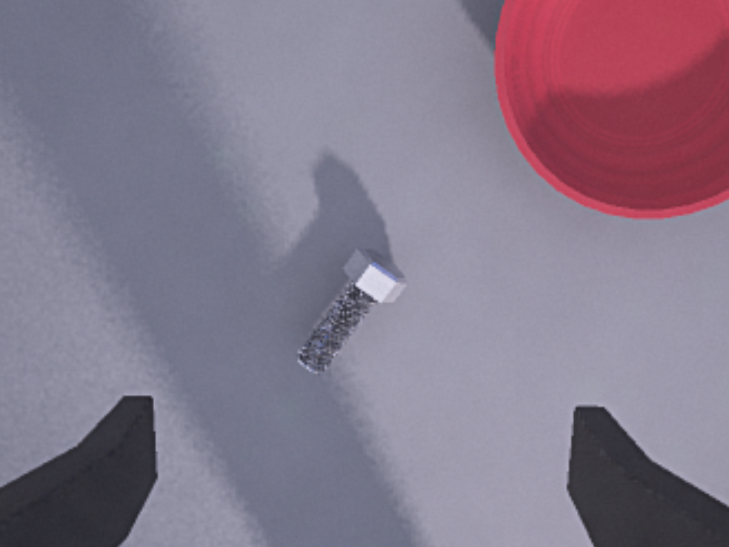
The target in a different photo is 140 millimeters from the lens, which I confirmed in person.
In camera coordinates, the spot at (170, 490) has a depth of 299 millimeters.
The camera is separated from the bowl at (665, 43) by 247 millimeters.
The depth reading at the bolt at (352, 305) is 262 millimeters.
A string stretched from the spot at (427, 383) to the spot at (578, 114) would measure 111 millimeters.
